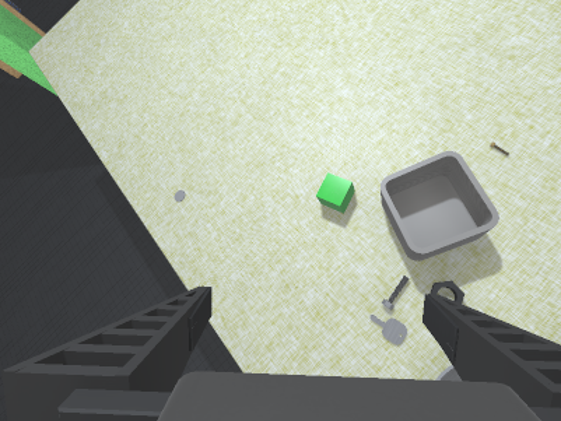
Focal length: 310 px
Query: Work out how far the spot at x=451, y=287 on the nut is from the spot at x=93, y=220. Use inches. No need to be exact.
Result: The distance is about 65 inches.
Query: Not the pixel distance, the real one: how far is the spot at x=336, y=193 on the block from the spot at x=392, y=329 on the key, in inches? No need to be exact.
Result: They're about 7 inches apart.
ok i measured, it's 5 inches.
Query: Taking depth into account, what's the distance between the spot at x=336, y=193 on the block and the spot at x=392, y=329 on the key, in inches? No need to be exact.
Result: It comes to 5 inches.
